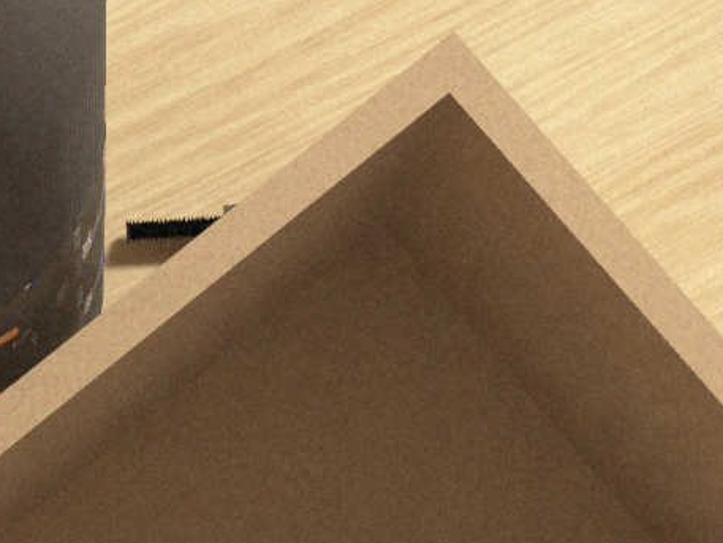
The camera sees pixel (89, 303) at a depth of 20.9in.
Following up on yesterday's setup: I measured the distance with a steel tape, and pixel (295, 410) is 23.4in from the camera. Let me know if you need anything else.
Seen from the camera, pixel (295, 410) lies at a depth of 23.4in.
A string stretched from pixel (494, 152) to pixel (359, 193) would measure 1.6in.
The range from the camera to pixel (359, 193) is 20.7in.
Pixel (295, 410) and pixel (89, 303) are 3.2in apart.
